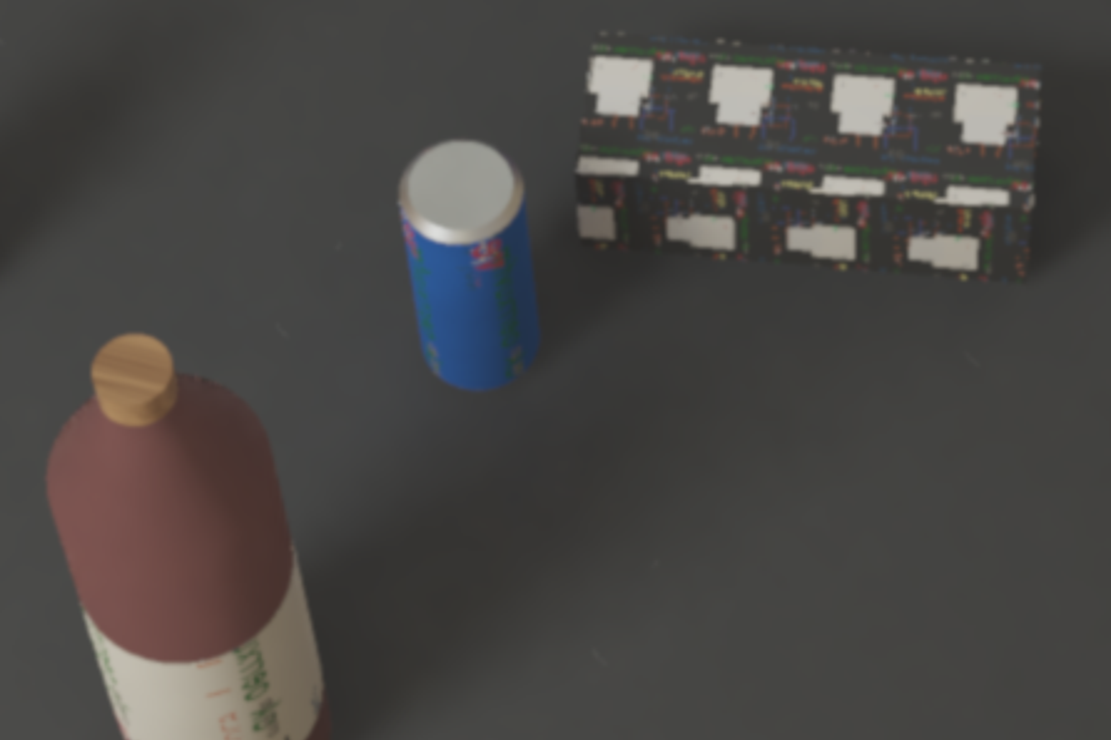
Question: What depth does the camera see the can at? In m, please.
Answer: approx. 1.8 meters

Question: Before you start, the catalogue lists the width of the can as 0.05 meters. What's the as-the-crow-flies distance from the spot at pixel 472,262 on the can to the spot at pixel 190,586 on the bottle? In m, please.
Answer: approx. 0.25 meters

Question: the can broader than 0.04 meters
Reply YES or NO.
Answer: YES

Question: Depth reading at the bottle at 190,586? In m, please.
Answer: approx. 1.6 meters

